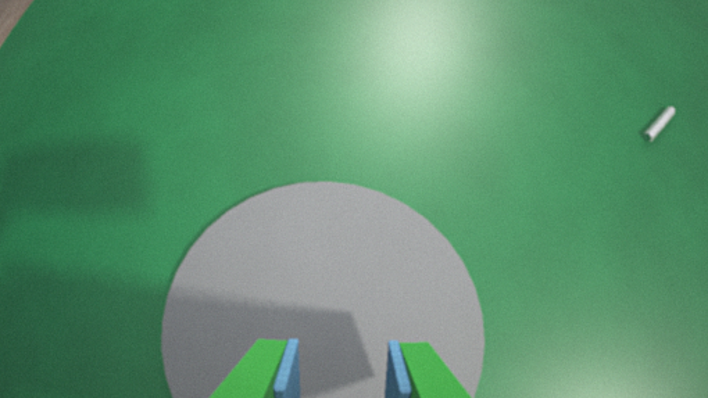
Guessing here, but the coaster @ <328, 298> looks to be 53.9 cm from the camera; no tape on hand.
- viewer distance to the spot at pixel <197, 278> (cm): 10.9
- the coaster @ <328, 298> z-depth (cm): 10.6
